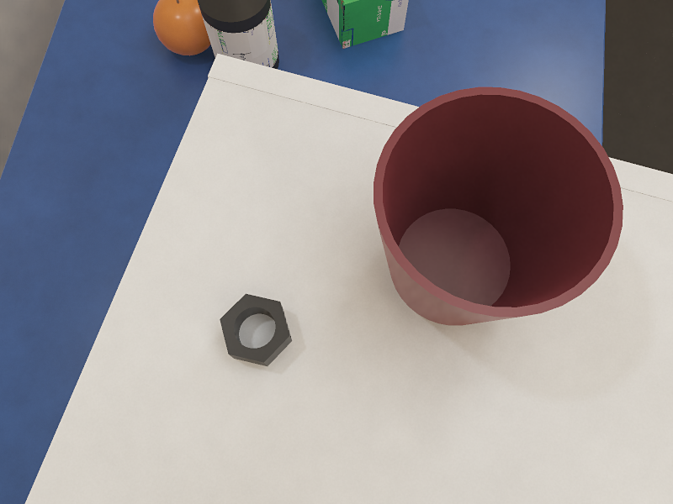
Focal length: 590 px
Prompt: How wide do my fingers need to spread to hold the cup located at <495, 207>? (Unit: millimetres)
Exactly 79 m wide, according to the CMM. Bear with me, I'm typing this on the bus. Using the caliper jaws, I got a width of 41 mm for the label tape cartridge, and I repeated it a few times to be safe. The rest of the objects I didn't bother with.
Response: It looks closer to 79 mm, so I'd double-check that 79 m.

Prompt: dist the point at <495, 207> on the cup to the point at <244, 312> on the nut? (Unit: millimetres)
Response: 116 mm.

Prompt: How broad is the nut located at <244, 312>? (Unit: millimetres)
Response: 25 mm.

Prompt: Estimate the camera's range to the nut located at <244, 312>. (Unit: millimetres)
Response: 246 mm.

